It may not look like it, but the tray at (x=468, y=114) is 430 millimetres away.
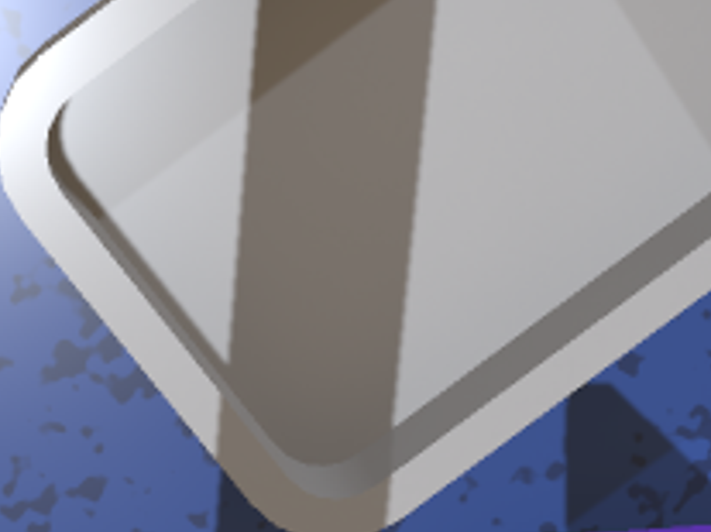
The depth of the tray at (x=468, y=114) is 430 millimetres.
